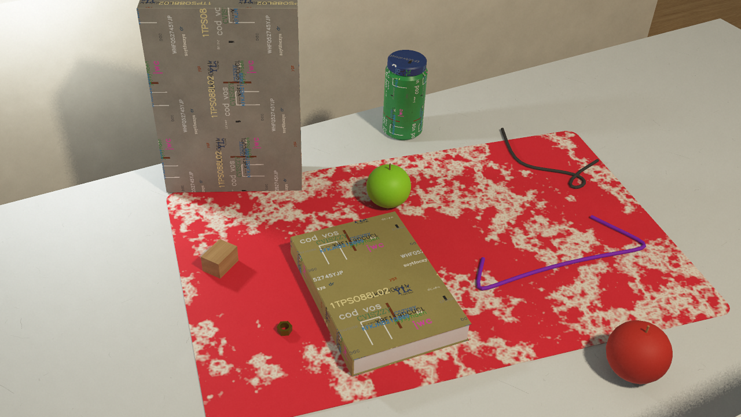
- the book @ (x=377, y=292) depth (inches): 38.4
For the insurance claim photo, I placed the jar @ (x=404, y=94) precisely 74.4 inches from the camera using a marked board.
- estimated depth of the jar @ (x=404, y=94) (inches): 74.4
